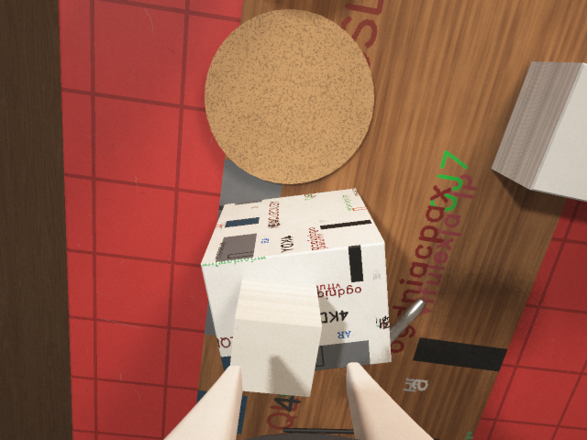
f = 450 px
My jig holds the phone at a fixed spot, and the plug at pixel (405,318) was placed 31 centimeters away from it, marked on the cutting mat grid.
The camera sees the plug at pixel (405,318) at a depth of 31 centimeters.
